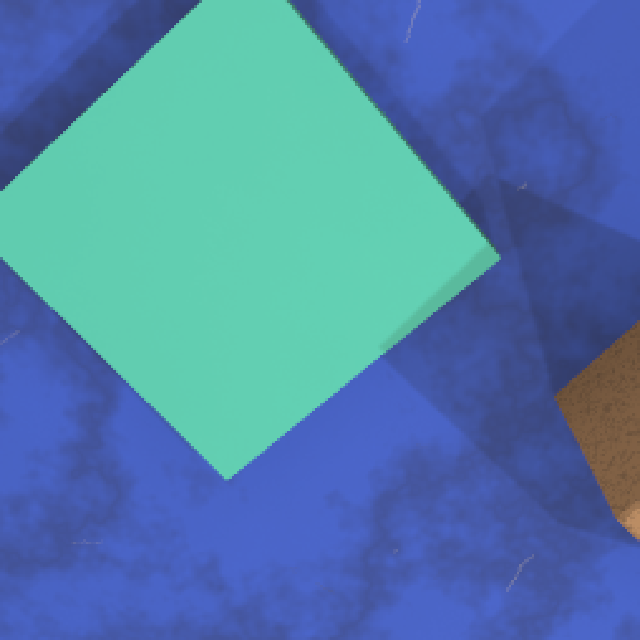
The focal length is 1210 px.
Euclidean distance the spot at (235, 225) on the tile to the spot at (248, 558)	0.083 metres
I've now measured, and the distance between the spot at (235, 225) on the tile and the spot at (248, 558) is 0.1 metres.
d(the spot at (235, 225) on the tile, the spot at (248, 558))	0.1 metres
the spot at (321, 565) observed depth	0.341 metres
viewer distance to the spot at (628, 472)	0.268 metres
